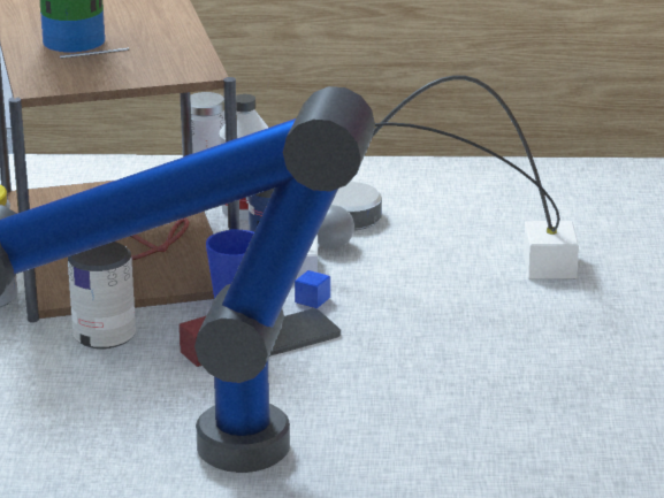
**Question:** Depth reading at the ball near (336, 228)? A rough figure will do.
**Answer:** 2.6 meters

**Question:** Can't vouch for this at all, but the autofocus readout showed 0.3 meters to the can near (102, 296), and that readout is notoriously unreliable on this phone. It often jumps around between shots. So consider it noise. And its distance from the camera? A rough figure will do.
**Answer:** 2.3 meters

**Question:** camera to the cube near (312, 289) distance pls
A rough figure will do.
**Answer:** 2.5 meters

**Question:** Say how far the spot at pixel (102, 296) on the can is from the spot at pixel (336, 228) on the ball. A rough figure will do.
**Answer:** 0.4 meters

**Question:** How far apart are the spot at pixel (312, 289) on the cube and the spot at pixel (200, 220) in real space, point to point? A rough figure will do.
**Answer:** 0.3 meters

